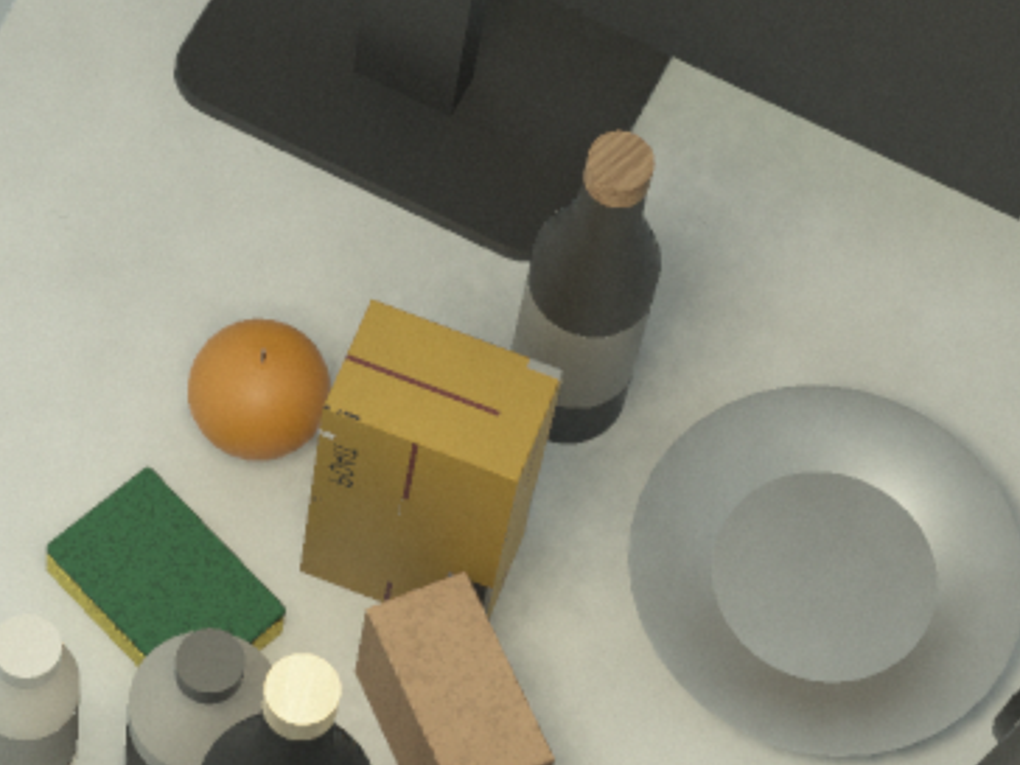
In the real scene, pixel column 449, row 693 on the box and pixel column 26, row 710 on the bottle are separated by 19 cm, point to point.
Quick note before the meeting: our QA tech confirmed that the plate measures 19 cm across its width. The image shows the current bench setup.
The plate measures 19 cm across.
